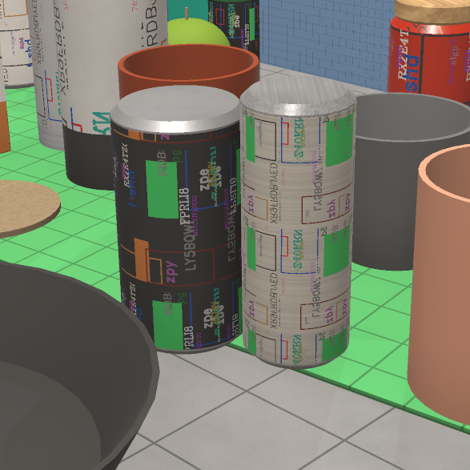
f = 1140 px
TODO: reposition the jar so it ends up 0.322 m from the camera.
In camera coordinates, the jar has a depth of 0.809 m.
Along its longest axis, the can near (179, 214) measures 0.133 m.
